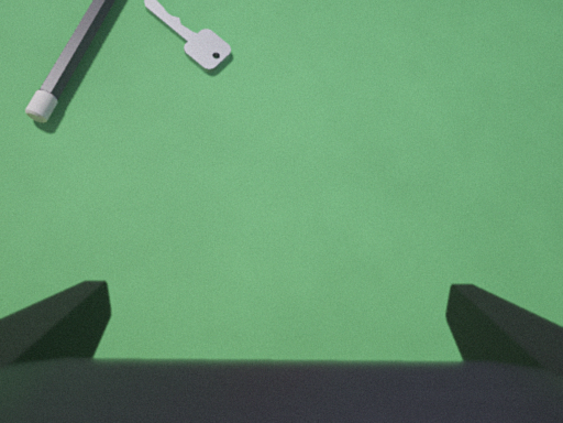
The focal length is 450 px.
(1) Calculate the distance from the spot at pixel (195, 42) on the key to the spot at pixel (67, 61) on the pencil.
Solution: Around 61 mm.
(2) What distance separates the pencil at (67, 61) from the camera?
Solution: I'd estimate 207 mm.
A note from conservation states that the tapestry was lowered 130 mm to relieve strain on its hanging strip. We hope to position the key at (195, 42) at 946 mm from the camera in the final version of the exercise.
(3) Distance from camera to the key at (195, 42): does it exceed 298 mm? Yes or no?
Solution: No
